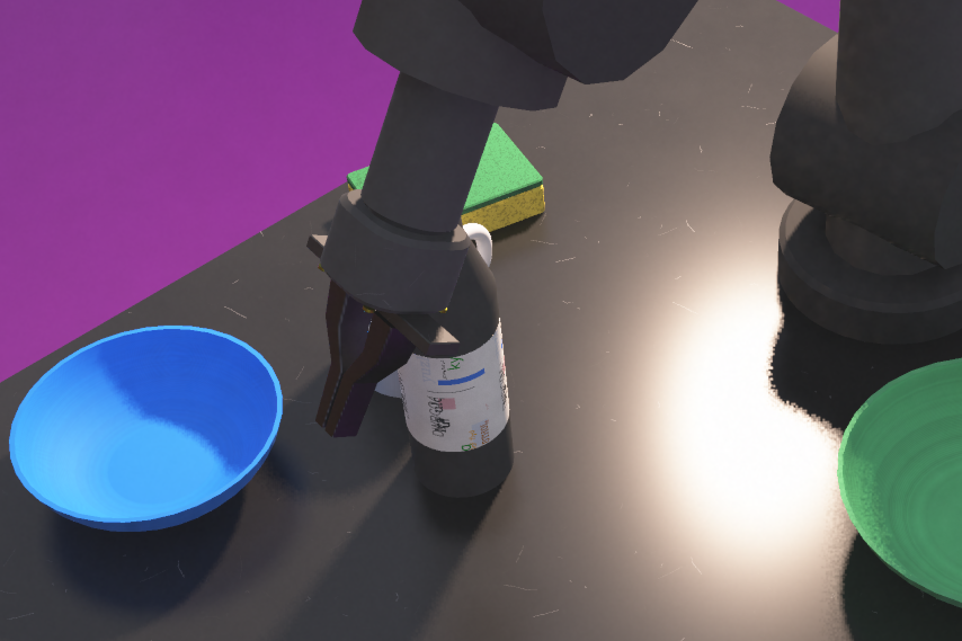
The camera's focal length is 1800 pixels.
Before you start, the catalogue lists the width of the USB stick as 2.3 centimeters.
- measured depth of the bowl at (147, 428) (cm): 108.9
